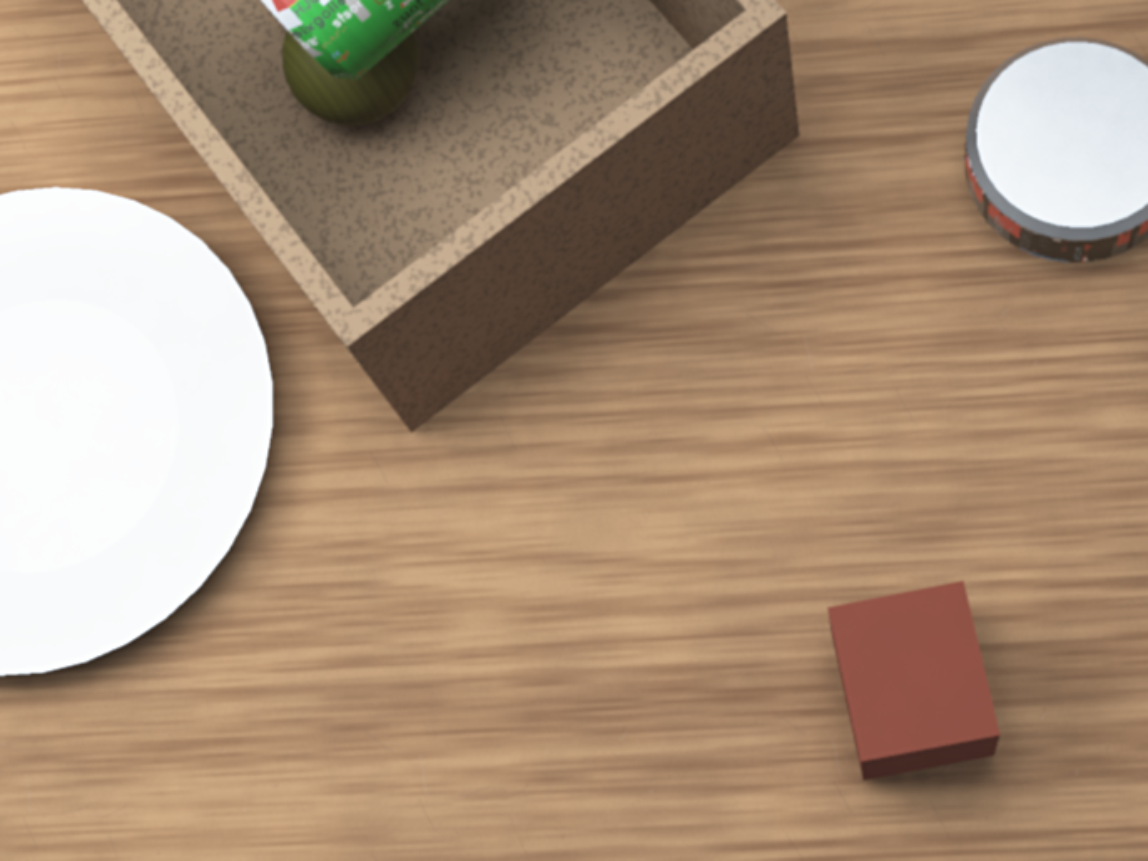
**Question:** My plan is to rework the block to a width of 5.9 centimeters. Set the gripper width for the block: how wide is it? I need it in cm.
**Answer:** 4.9 cm

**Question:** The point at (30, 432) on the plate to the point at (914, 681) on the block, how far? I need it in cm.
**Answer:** 37.6 cm

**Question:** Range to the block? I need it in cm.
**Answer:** 84.5 cm

